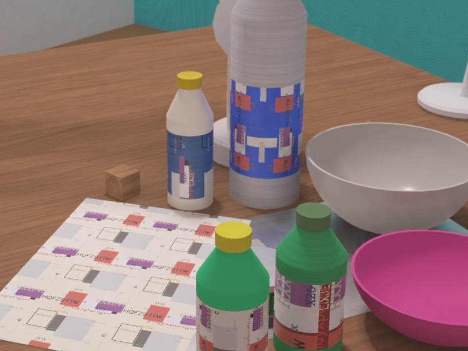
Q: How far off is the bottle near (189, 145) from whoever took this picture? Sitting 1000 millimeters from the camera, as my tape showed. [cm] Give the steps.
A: Depth = 100.0 cm (as stated)
No estimate is needed, so the answer is 100.0 cm.
